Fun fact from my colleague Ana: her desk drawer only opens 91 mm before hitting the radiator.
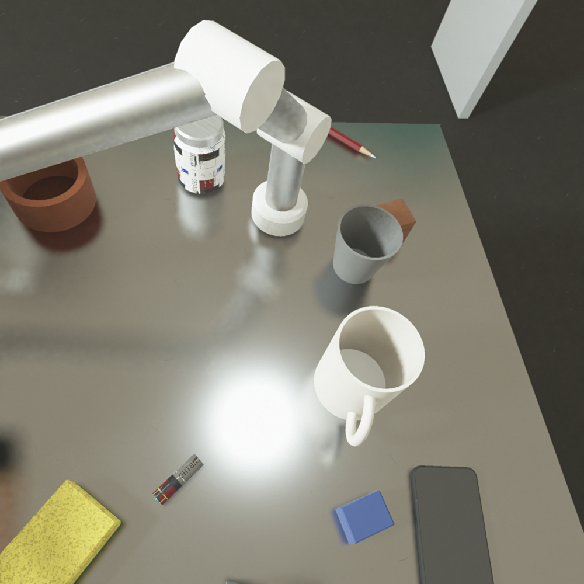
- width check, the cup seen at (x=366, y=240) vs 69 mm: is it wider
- yes
